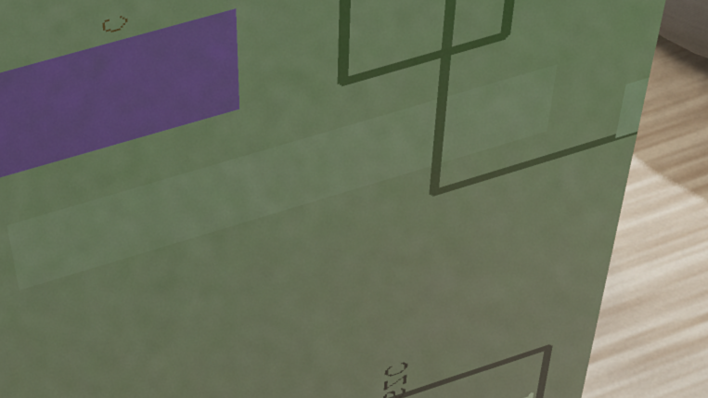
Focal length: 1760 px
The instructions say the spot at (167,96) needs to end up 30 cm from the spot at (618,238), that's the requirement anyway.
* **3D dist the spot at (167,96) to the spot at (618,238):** 22 cm
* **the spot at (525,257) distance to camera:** 22 cm
